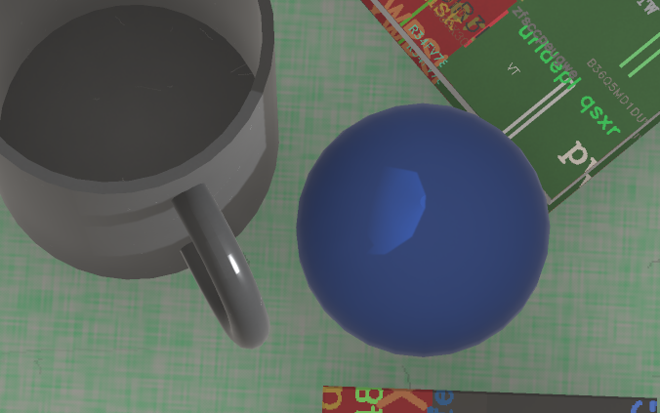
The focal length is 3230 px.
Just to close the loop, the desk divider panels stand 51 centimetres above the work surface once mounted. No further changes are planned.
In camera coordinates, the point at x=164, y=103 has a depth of 88.8 centimetres.
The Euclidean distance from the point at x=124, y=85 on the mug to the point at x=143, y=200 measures 10.4 centimetres.
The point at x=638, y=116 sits 87.2 centimetres from the camera.
